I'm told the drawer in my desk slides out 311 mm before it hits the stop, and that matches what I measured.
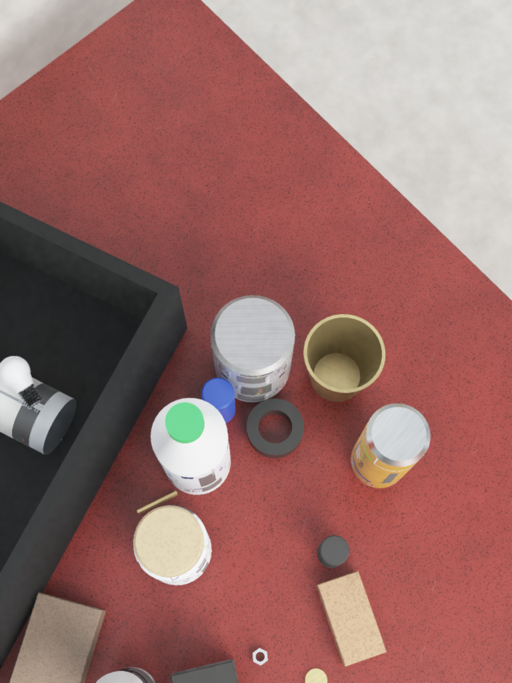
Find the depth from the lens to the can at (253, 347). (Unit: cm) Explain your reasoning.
Actual size ~ 7.0 cm
Edges: (212, 348), (293, 348)
Size in the image = 293 - 212 = 81 px
Focal length ~ 950 px
Distance from the camera = focal length * actual size / size in the image = 950 * 7.0 / 81 = 82.1 cm
